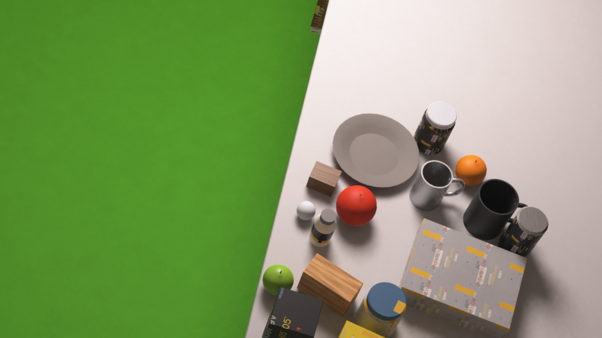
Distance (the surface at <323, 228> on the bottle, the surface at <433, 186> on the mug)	25 cm
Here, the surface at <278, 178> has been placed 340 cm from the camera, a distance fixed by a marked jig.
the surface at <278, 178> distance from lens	340 cm
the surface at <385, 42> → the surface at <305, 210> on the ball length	53 cm
